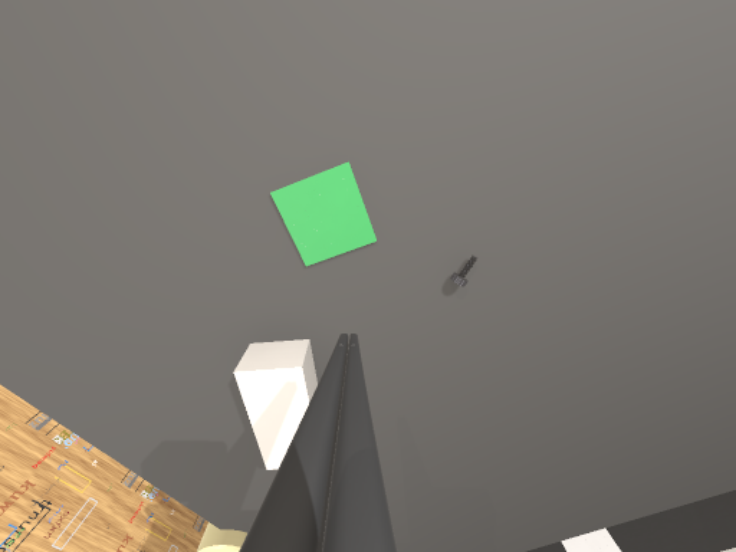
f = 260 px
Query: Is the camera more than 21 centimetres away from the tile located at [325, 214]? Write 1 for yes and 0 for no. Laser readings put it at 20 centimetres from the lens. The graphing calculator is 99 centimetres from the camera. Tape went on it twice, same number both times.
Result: 0.
